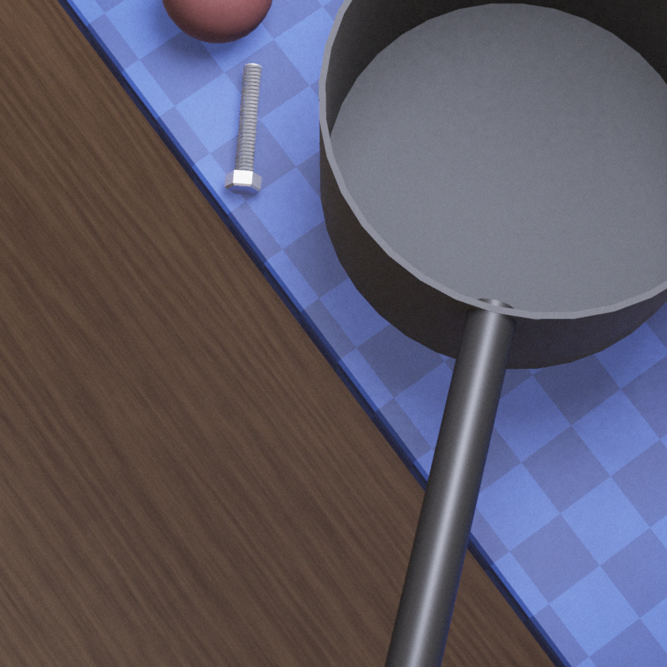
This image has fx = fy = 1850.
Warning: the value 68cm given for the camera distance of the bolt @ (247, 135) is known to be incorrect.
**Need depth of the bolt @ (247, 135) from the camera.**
92cm

